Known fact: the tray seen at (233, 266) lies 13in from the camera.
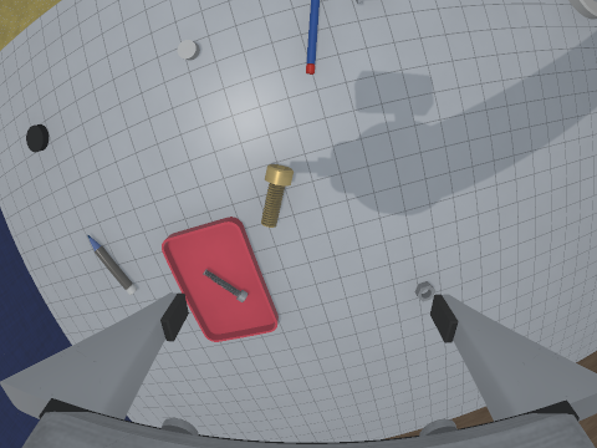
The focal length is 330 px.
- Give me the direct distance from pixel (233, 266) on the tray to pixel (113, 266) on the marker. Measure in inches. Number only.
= 5.5
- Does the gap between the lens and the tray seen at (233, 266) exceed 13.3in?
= No
